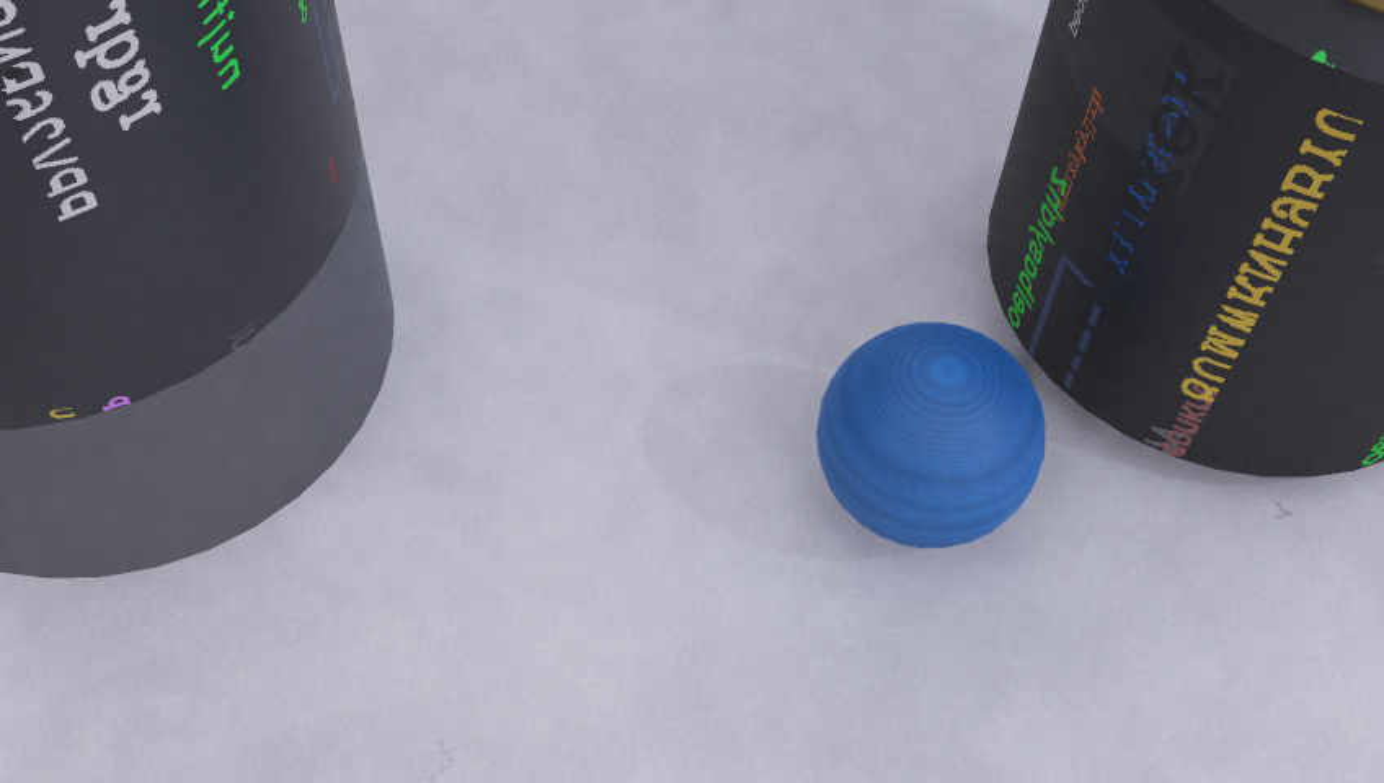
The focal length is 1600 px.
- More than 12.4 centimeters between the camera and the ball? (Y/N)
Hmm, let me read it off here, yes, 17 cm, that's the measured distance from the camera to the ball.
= Y.
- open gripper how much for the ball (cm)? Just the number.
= 2.5
